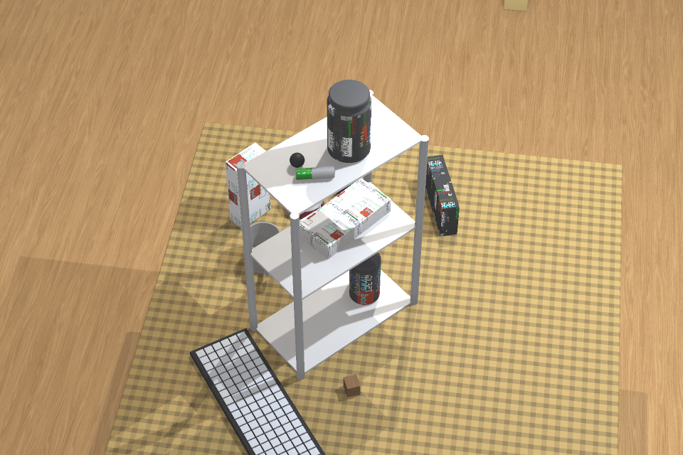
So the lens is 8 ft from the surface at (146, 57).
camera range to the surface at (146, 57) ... 8 ft.
